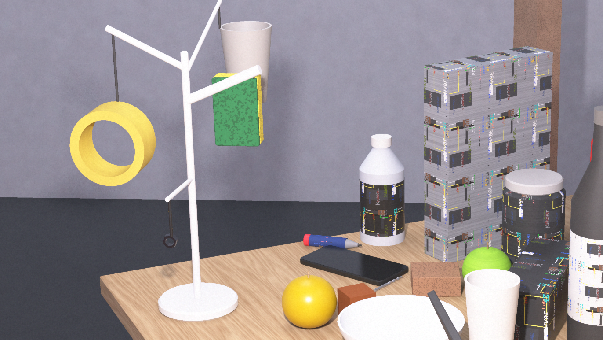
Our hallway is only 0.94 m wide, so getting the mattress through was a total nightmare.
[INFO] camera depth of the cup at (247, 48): 1.85 m.
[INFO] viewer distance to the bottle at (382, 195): 1.98 m.
